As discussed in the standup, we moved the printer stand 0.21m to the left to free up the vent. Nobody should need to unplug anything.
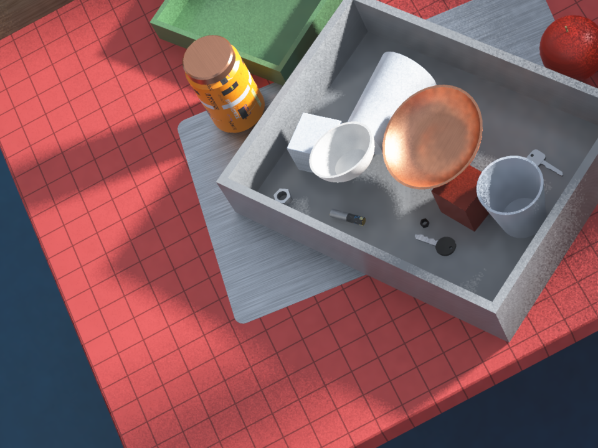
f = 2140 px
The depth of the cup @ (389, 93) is 2.55m.
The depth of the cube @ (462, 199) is 2.47m.
